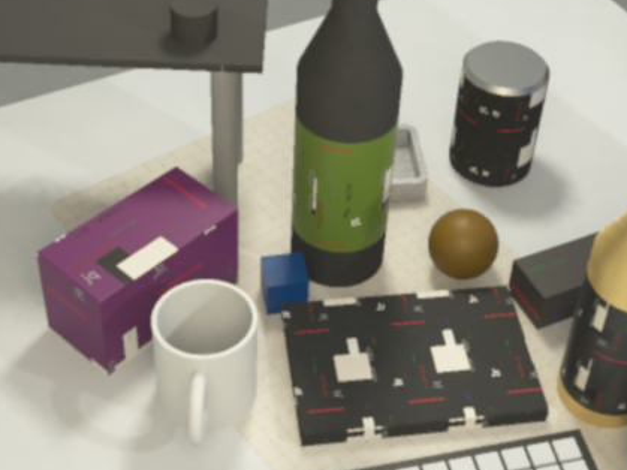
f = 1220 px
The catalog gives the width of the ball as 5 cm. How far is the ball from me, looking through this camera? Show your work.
Physical size = 5.0 cm (given)
Edge pixels: (431, 259), (494, 228)
Size in the image = sqrt((494 - 431)**2 + (259 - 228)**2) = 70 px
Distance = focal length * physical size / size in the image = 1220 * 5.0 / 70 = 87.1 cm
